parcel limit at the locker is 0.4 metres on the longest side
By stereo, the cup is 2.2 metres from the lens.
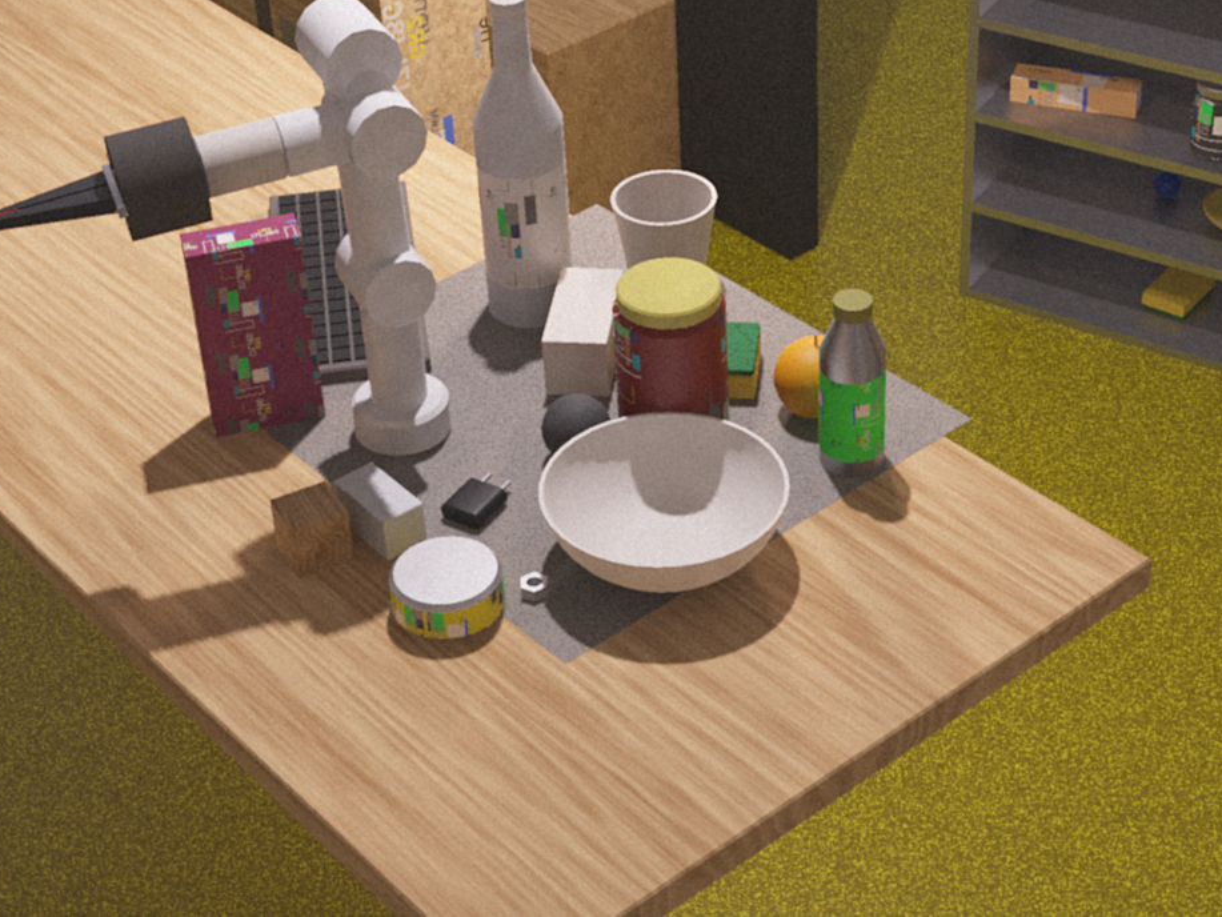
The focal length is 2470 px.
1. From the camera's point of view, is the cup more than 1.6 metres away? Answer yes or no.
Yes.
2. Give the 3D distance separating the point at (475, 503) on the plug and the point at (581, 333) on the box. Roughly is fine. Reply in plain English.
Going straight from the point at (475, 503) on the plug to the point at (581, 333) on the box covers 0.2 metres.
